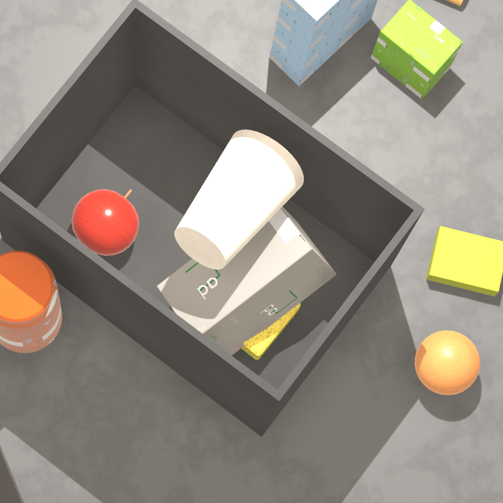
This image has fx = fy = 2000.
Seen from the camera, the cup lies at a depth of 1.68 meters.
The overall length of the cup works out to 0.12 meters.
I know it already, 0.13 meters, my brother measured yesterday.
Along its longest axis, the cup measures 0.13 meters.
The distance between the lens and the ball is 1.9 meters.
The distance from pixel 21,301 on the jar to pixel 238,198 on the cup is 0.22 meters.
